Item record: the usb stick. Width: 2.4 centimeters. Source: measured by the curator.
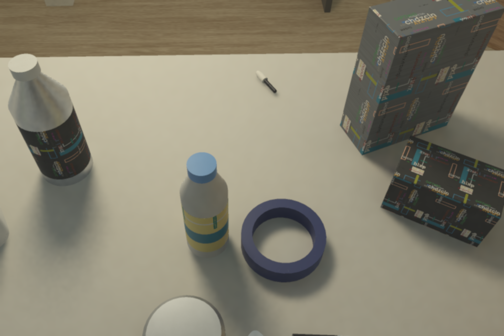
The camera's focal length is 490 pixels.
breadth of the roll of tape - 10.1 centimeters.
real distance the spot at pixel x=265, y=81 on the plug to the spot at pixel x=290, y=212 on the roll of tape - 24.9 centimeters.
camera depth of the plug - 77.7 centimeters.
